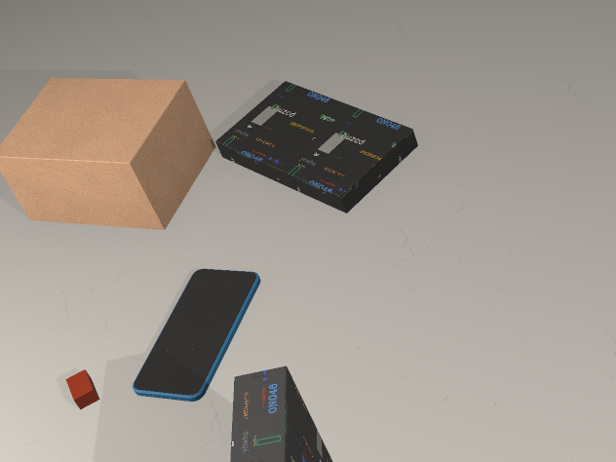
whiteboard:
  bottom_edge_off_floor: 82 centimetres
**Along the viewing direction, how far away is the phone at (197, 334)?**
~119.4 centimetres

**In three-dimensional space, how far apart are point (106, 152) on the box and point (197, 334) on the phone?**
~22.6 centimetres

